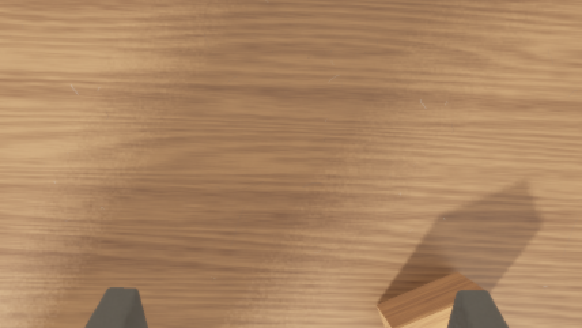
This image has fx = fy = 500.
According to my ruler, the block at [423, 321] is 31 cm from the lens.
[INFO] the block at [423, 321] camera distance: 31 cm
